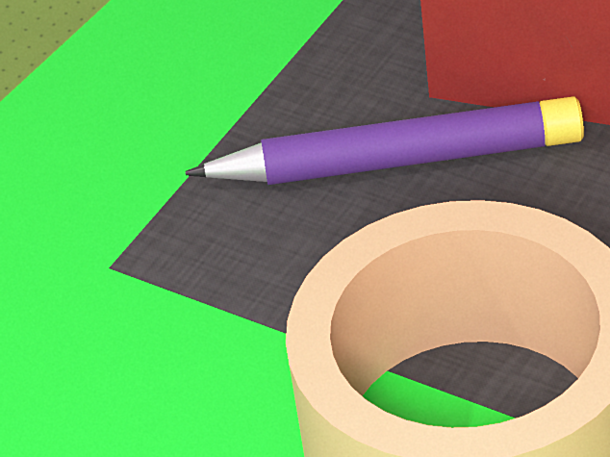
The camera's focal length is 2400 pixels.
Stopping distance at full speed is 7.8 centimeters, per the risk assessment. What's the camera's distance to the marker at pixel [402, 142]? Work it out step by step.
Real size ≈ 1.4 cm
Edge pixels: (380, 123), (386, 167)
Size in the image = √((386 − 380)² + (167 − 123)²) = 44 px
Depth = focal length × real size / size in the image = 2400 × 1.4 / 44 = 76.4 cm
